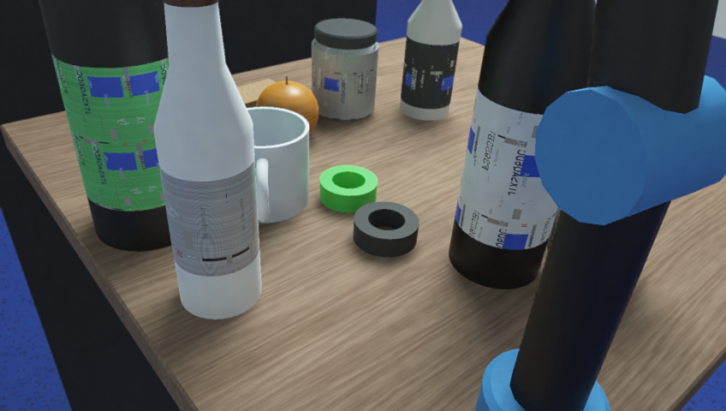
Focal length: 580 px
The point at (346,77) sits 65.6 cm from the camera.
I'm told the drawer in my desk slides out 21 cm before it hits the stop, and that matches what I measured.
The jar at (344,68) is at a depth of 65.1 cm.
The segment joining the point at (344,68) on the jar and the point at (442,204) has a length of 20.4 cm.
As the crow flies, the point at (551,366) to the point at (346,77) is 44.2 cm.
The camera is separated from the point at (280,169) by 48.8 cm.
